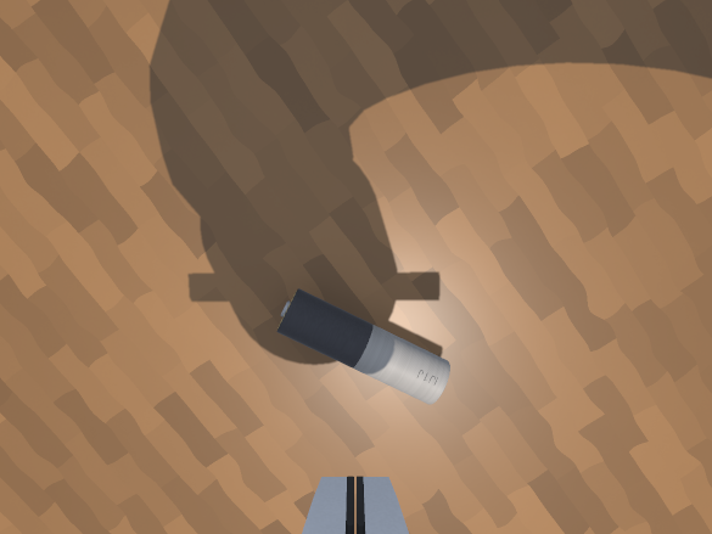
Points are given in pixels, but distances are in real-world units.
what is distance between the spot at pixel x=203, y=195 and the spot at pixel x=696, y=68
0.189 m
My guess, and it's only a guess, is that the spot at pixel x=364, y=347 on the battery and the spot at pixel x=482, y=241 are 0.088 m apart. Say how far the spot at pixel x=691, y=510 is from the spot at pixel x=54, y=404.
0.273 m
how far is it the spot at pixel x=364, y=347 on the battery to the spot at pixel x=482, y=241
0.062 m
